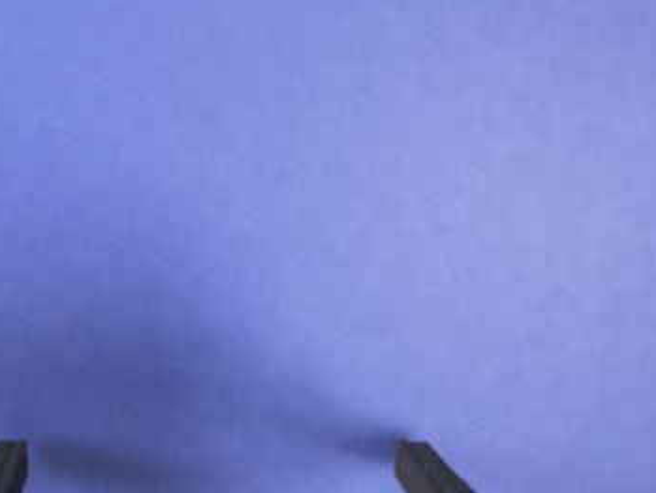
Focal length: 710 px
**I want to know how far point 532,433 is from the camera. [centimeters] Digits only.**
14.1

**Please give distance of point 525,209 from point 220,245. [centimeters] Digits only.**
5.1

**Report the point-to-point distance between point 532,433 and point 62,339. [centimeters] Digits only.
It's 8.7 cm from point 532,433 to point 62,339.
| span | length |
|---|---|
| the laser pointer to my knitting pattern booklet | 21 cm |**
8.7

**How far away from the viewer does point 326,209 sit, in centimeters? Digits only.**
12.4

